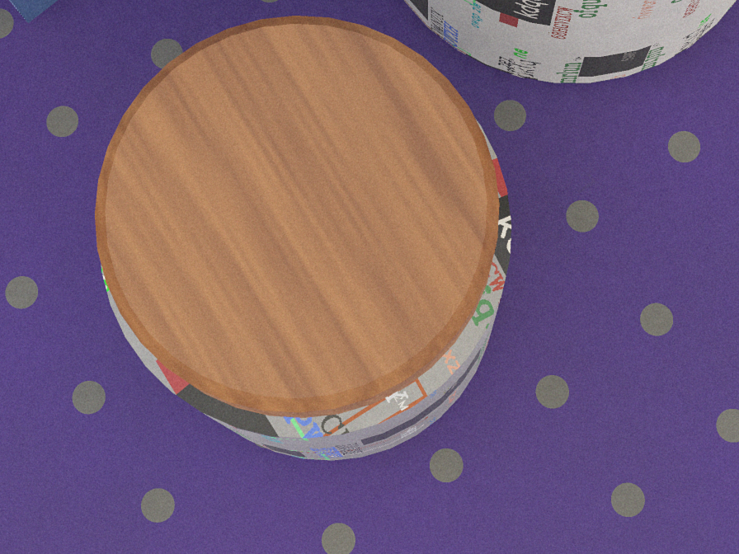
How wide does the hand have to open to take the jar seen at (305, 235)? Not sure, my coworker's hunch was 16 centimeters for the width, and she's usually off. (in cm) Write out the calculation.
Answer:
Depth ≈ 27.4 cm
Edges: (100, 176), (501, 290)
Span in pixels = √((501 − 100)² + (290 − 176)²) = 417 px
Focal length ≈ 1700 px
True span = depth × span in pixels / focal length = 27.4 × 417 / 1700 = 6.7 cm
